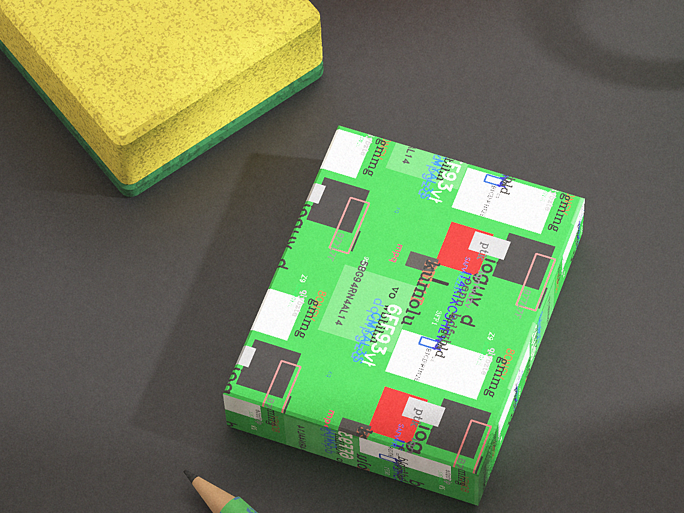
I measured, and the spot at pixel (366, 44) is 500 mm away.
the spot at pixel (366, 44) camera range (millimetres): 500
